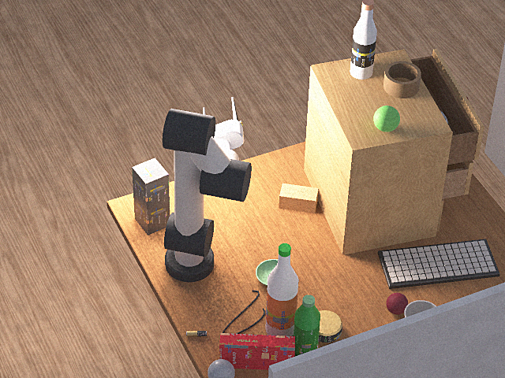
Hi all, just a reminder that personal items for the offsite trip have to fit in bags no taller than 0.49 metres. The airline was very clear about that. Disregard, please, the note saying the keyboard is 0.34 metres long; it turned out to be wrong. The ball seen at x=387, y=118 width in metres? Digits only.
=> 0.06
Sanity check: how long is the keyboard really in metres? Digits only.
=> 0.3
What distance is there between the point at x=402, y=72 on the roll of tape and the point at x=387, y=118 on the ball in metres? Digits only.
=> 0.24
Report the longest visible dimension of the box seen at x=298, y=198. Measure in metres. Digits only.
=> 0.1
